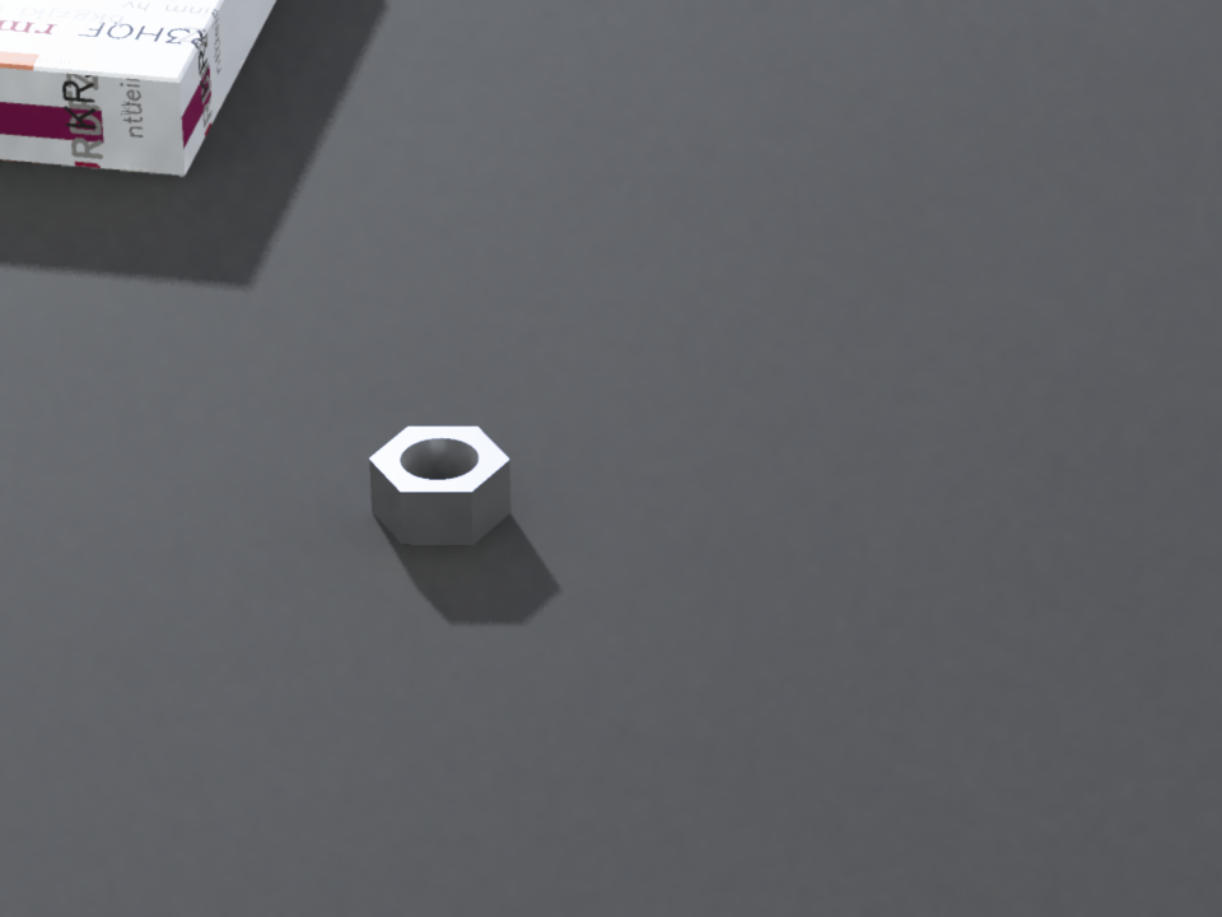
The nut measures 0.03 meters across.
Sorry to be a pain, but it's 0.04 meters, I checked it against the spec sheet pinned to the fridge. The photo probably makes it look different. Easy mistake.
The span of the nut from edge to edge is 0.04 meters.
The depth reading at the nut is 1.72 meters.
